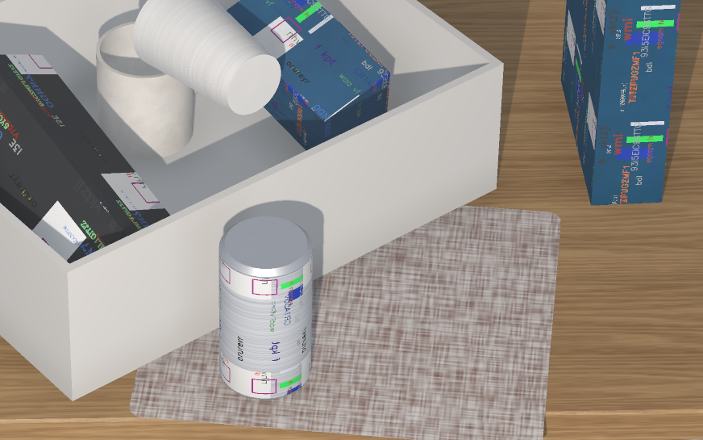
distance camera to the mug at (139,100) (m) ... 2.7
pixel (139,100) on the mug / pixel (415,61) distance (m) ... 0.2
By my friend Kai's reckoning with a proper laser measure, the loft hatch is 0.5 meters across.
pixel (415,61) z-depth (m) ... 2.7
